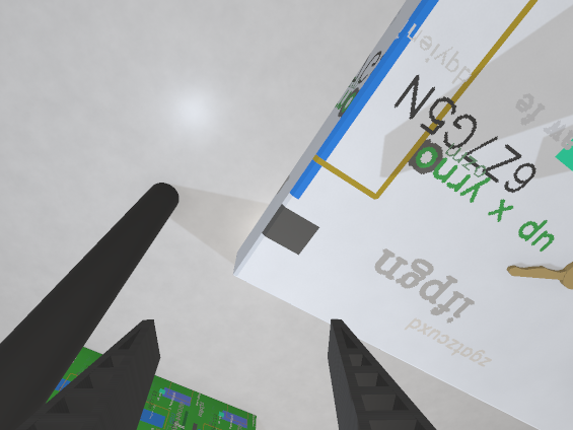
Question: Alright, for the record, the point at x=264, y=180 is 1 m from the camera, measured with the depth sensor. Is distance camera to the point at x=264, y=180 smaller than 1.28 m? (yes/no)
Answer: yes

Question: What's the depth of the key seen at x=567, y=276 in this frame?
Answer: 0.196 m

